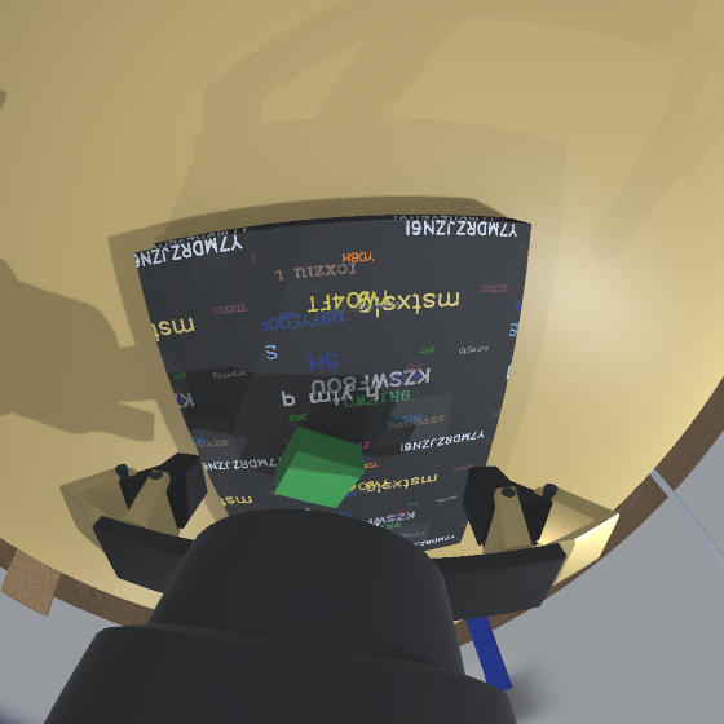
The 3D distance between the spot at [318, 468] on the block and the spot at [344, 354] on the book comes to 39 millimetres.
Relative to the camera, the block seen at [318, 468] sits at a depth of 109 millimetres.
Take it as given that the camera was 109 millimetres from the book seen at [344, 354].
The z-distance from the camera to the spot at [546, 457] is 181 millimetres.
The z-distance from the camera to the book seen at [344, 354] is 109 millimetres.
